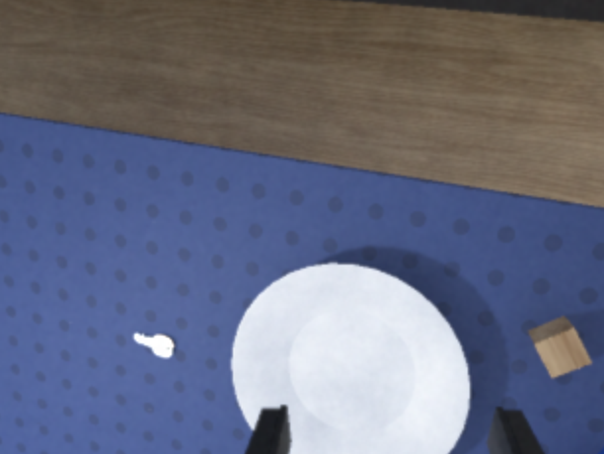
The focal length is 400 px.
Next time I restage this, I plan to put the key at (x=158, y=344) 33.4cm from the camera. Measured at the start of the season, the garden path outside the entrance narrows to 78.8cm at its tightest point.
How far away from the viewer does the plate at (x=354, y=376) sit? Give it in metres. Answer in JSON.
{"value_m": 0.307}
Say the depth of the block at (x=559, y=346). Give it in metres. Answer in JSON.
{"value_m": 0.227}
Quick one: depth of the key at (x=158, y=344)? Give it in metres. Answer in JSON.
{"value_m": 0.375}
